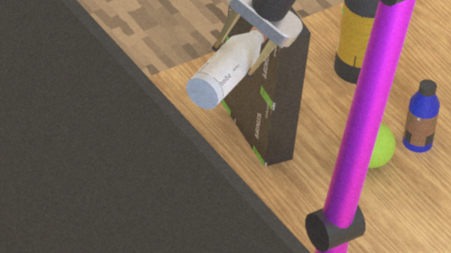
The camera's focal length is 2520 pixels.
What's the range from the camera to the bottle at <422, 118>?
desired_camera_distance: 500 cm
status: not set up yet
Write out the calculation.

Real size ~ 5.2 cm
Edges: (407, 113), (437, 118)
Size in the image = sqrt((437 - 407)**2 + (118 - 113)**2) = 30 px
Distance from the camera = focal length * real size / size in the image = 2520 * 5.2 / 30 = 436.8 cm
